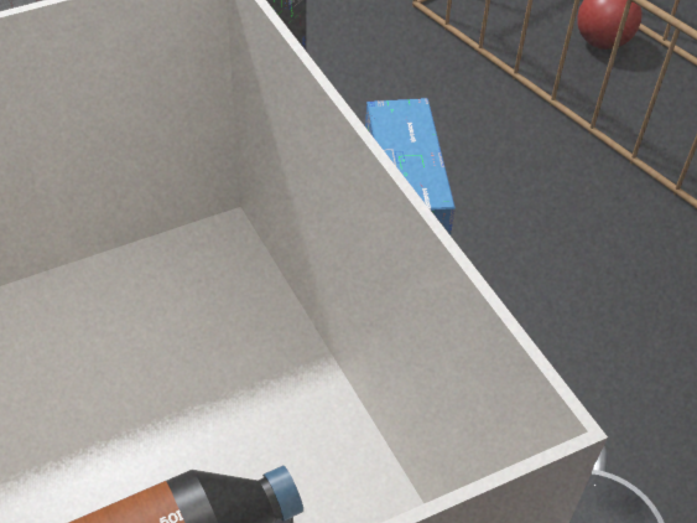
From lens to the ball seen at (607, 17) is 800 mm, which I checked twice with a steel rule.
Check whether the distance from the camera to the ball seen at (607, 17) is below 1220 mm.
yep
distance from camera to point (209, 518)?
around 461 mm
